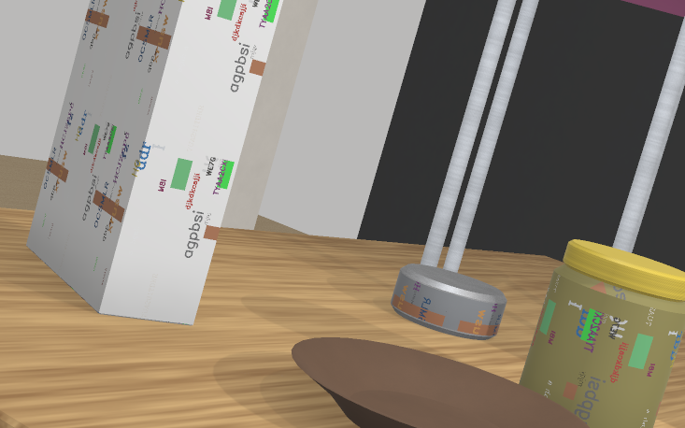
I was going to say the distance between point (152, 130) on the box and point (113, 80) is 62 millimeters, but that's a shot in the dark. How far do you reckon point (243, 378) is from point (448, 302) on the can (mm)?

roughly 284 millimeters

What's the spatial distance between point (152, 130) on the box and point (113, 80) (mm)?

roughly 68 millimeters

